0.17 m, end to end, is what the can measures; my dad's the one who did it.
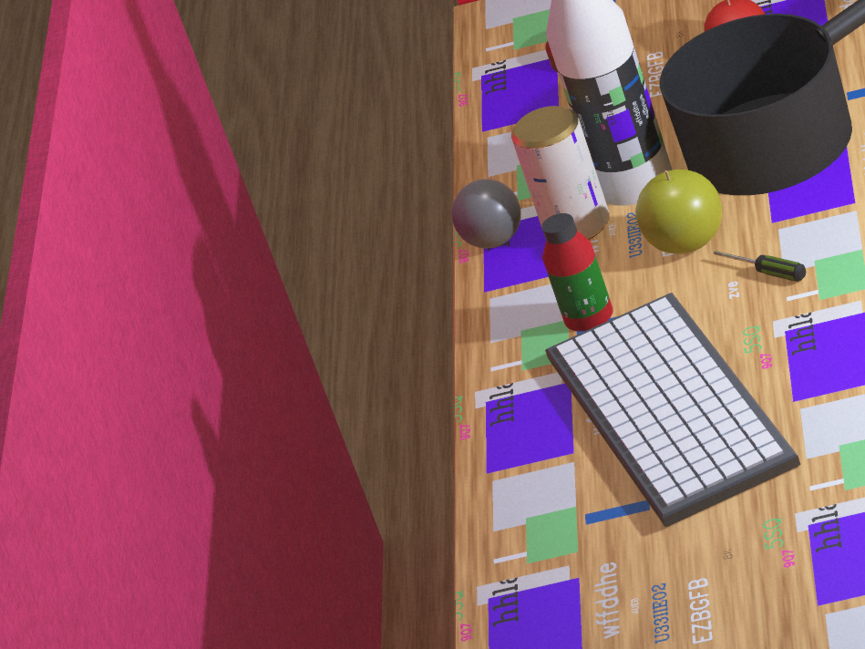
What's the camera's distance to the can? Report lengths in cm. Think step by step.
Actual size = 17.0 cm (as stated)
Opposite edges: (538, 108), (579, 230)
Size in pixels = √((579 - 538)² + (230 - 108)²) = 129 px
Focal length ≈ 3990 px
Depth = focal length · actual size / size in pixels = 3990 · 17.0 / 129 = 525.8 cm
